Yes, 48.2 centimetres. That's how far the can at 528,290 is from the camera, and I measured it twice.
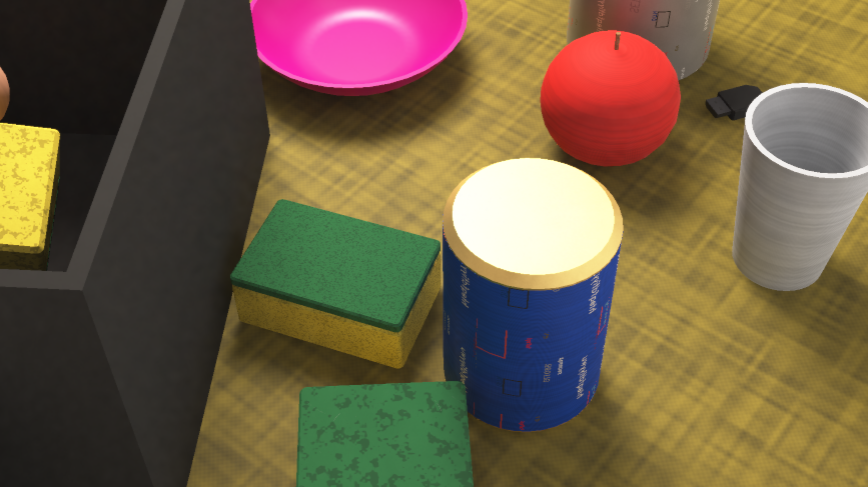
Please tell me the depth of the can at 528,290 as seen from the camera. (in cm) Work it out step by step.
Depth = 48.2 cm, as given
So the depth is 48.2 cm.
